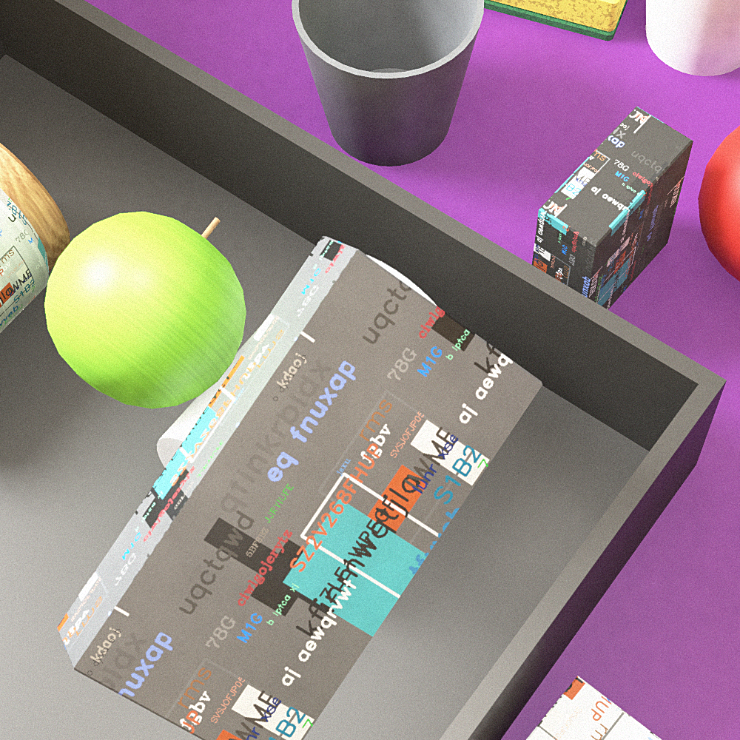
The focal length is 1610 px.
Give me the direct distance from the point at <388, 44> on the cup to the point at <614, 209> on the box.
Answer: 177 millimetres.
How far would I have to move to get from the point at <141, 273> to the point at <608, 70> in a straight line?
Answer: 303 millimetres.
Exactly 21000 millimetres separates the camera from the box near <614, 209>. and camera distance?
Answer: Roughly 657 millimetres. The 21000 millimetres figure must have the wrong number or unit.
